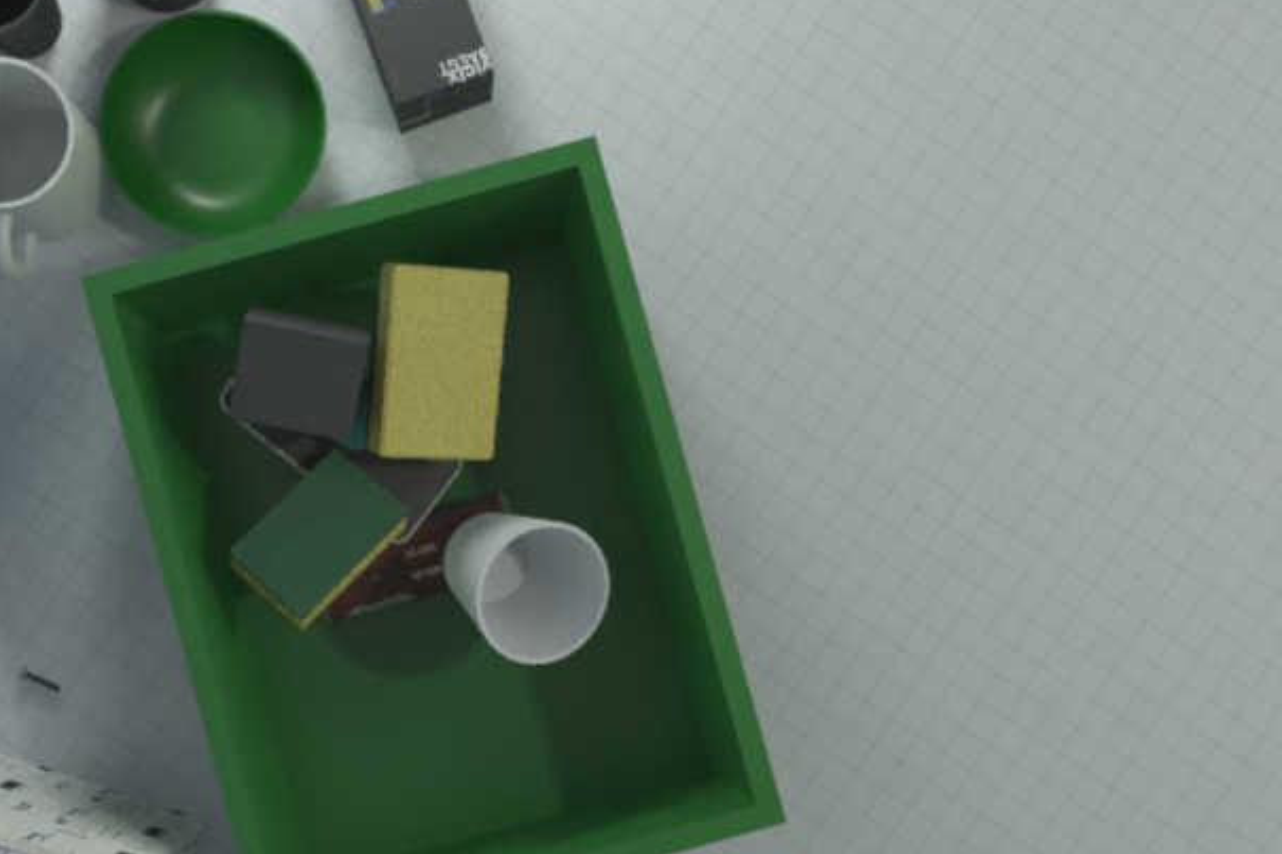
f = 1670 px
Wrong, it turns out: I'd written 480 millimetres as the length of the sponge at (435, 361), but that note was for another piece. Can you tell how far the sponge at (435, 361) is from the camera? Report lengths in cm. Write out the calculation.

Real span ~ 10.9 cm
Opposite edges: (429, 455), (443, 267)
Apparent span = sqrt((443 - 429)**2 + (455 - 267)**2) = 189 px
Depth = focal length * real span / apparent span = 1670 * 10.9 / 189 = 96.3 cm
